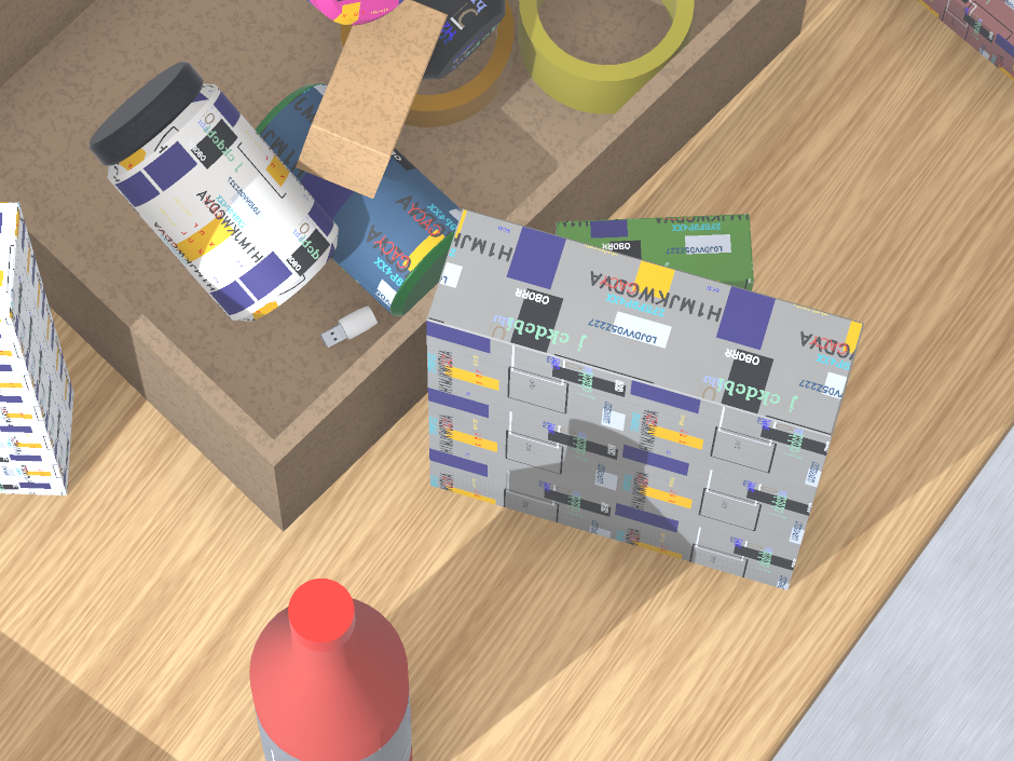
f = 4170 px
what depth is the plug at That's 2.23 m.
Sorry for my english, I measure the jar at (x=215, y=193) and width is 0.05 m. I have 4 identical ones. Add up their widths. It works out to 0.2 m.
